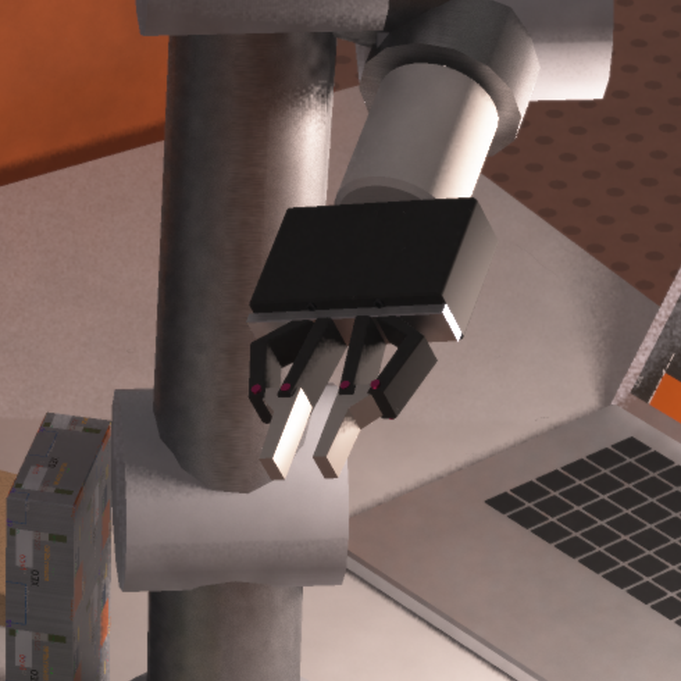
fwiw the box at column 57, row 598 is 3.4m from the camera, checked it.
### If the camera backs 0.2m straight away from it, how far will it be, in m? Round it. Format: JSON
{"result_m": 3.6}

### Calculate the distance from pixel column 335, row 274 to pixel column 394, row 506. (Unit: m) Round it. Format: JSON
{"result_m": 0.7}

